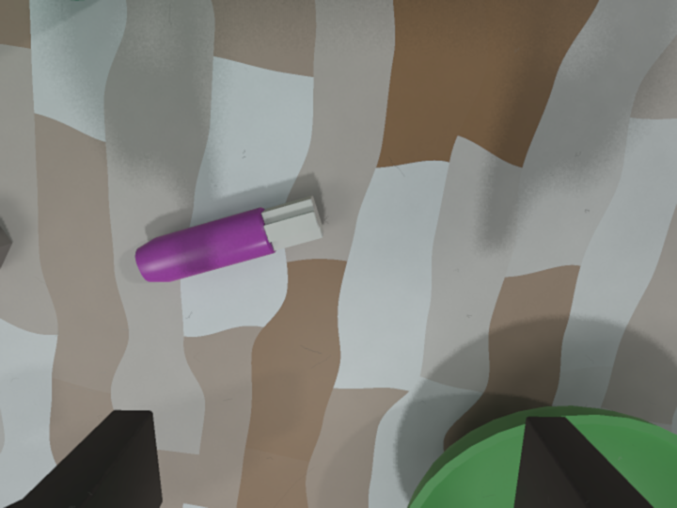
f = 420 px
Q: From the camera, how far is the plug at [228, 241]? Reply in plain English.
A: I'd estimate 0.118 m.
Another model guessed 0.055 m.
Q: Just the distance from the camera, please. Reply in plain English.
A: Estimated at 0.118 m.
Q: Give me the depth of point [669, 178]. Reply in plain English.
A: Roughly 0.123 m from the viewpoint.
